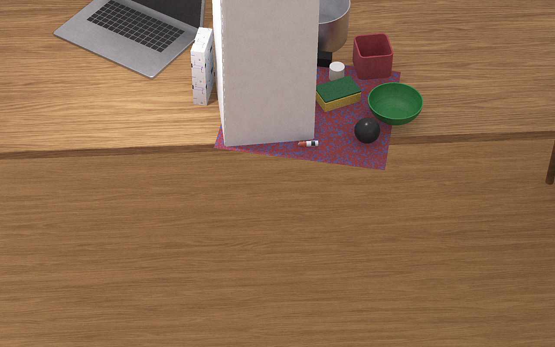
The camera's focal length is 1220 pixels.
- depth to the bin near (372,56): 3.3 metres
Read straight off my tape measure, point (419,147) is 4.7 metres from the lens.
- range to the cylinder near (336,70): 3.6 metres
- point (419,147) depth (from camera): 4.7 metres
